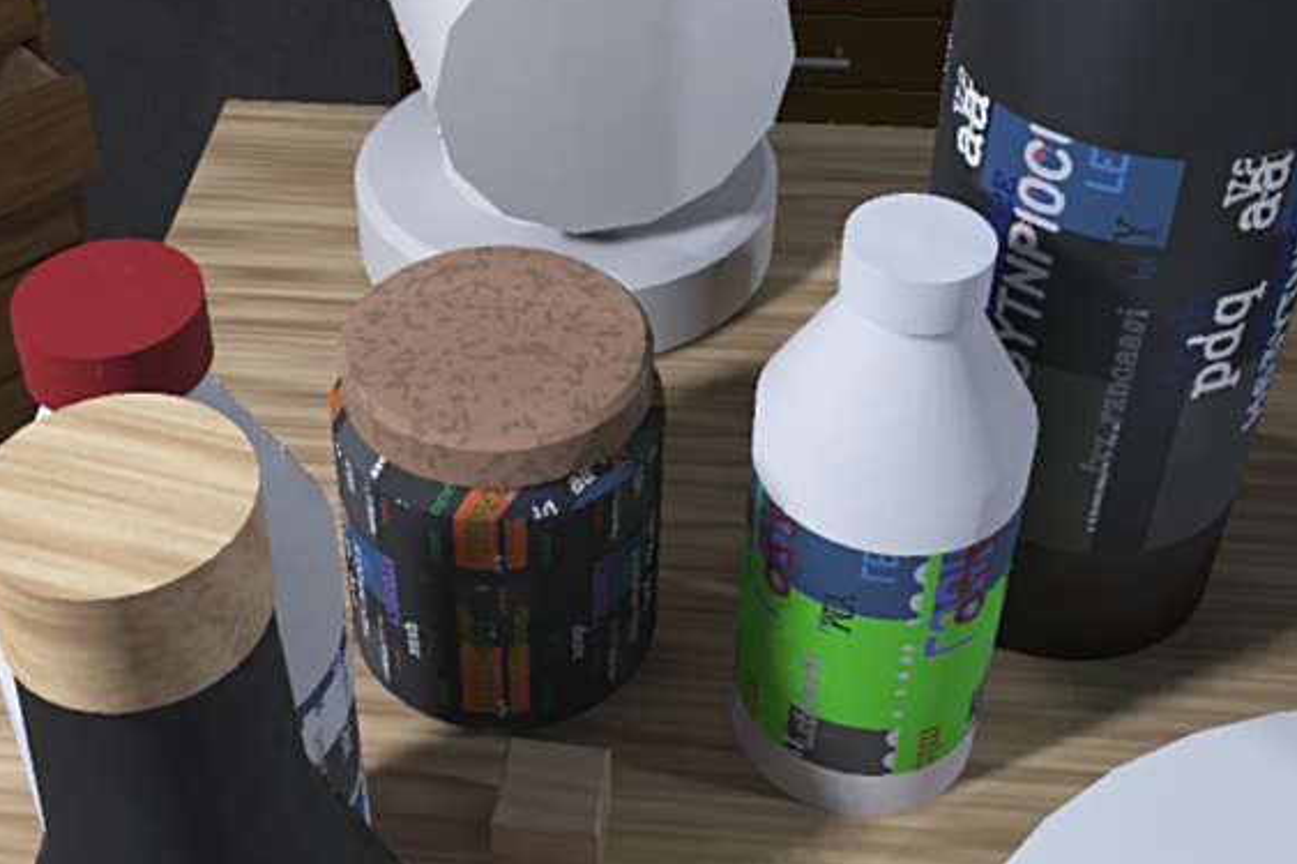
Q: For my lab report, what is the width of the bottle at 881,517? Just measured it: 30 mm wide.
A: 30 mm.
